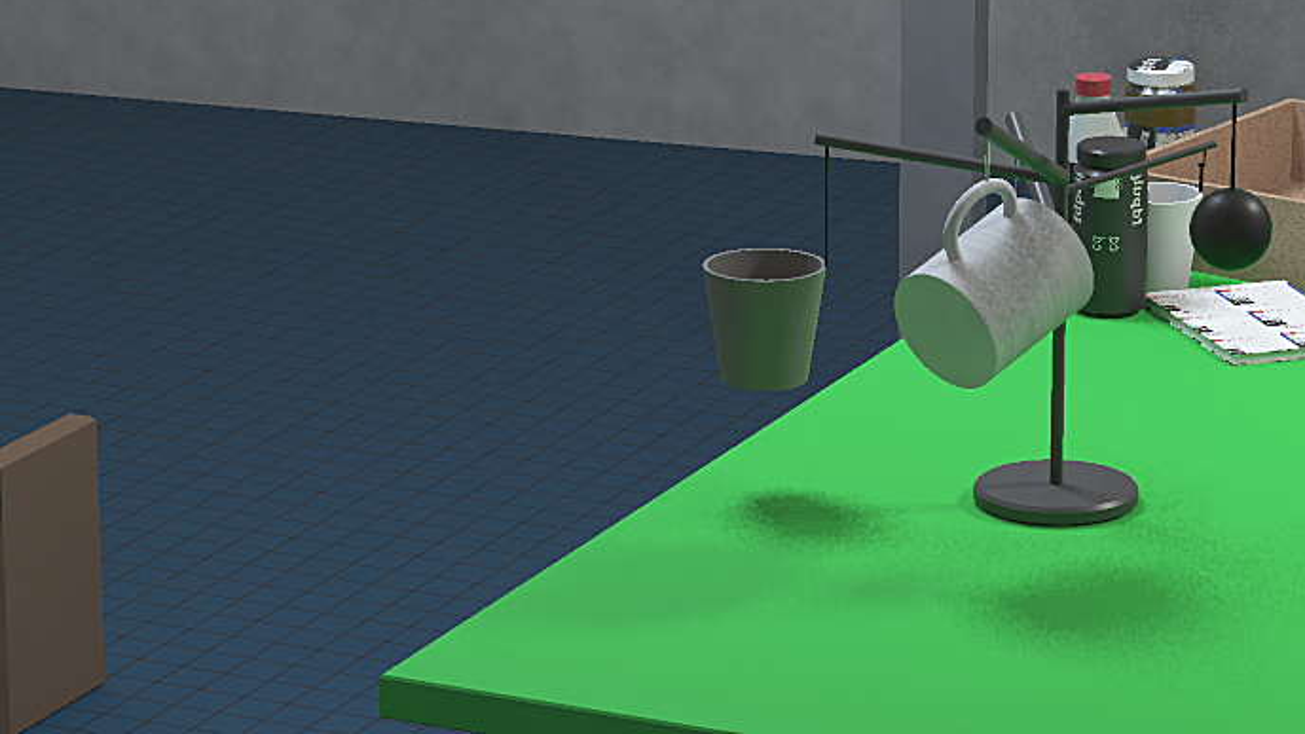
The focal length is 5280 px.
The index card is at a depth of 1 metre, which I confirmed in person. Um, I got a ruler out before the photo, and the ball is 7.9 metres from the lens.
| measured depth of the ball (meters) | 7.9 |
